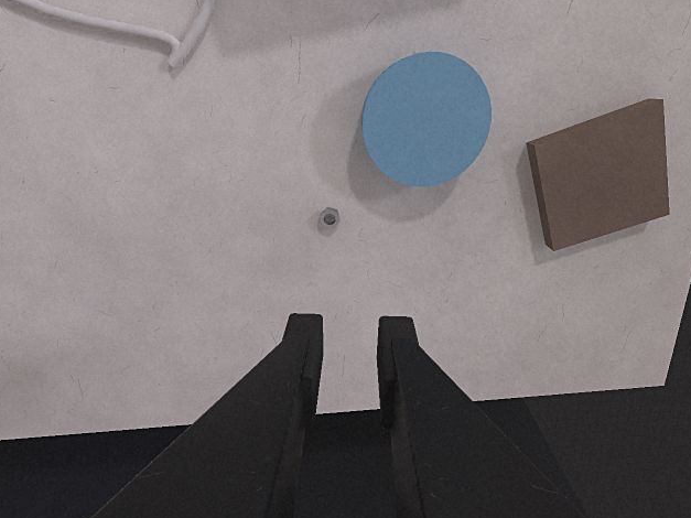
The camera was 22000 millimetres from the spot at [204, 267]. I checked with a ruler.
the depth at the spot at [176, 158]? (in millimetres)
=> Close to 203 millimetres.
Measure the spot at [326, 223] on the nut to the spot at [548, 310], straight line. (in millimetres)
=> Estimated: 140 millimetres.
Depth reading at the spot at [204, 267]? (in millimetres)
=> 22000 millimetres can't be right. It looks like about 227 millimetres.
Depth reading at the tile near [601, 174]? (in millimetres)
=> Roughly 195 millimetres.
